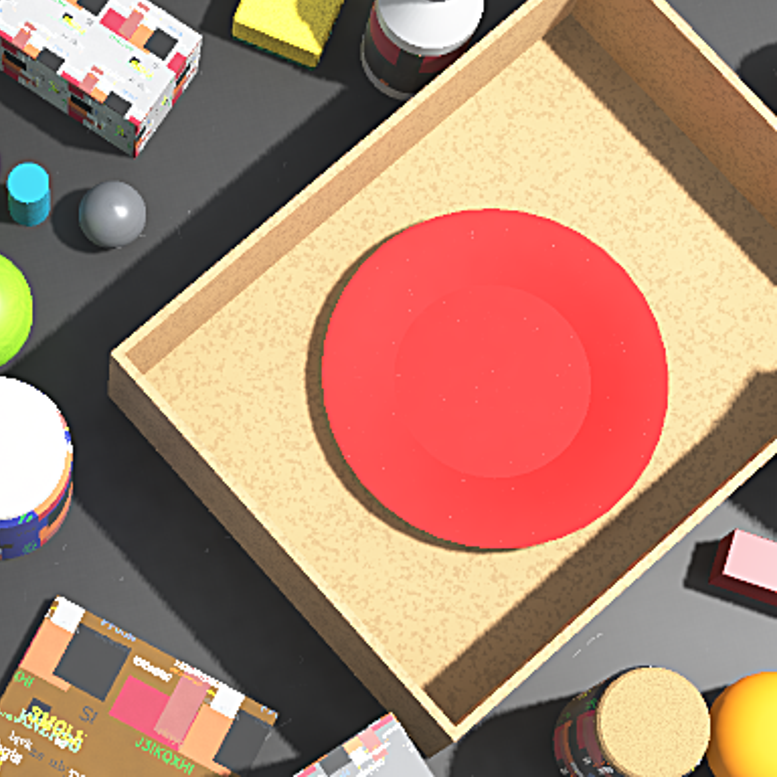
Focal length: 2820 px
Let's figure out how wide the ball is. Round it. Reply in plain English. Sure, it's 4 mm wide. I think there's been a mix-up: it looks like 4 cm, not 4 mm.
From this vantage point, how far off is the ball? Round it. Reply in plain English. Looks like 176 cm.
